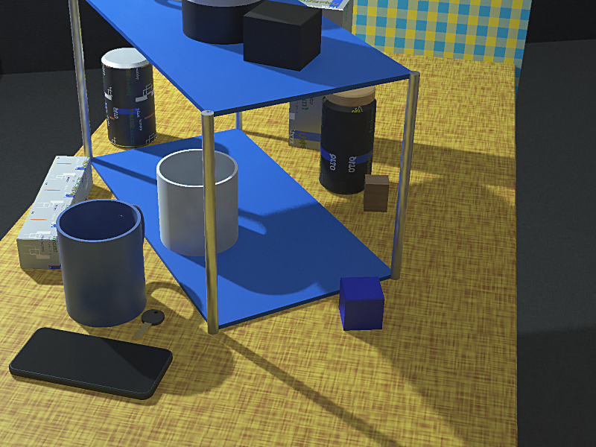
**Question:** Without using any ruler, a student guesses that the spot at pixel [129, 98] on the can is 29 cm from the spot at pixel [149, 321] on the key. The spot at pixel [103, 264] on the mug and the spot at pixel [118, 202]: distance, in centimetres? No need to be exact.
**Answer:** About 8 cm

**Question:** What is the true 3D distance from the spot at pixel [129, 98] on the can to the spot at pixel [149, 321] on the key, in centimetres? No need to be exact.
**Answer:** About 40 cm

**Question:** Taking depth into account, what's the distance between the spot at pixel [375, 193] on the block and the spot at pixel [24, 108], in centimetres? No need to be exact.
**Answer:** About 233 cm

